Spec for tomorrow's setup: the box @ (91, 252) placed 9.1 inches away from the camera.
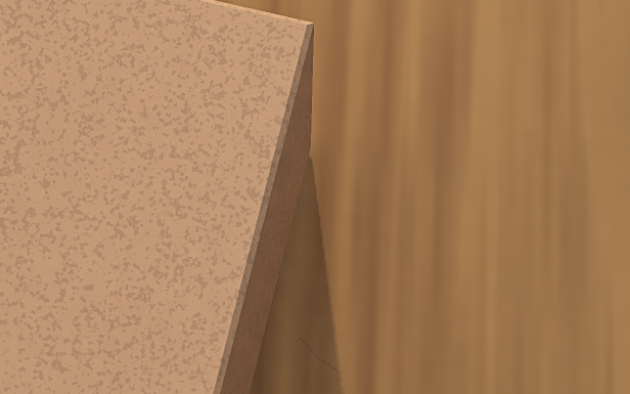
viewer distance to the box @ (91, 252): 11.1 inches
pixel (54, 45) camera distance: 11.5 inches
